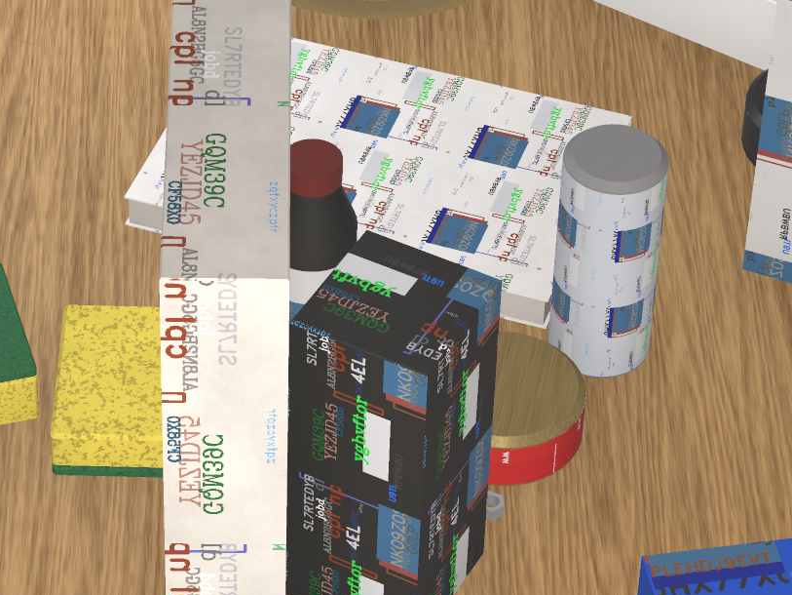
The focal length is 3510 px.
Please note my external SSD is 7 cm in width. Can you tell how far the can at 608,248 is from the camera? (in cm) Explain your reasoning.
Real size ≈ 5.2 cm
Endpoints: (556, 245), (658, 256)
Size in pixels = √((658 - 556)² + (256 - 245)²) = 103 px
Distance from the camera = focal length · real size / size in pixels = 3510 · 5.2 / 103 = 177.2 cm
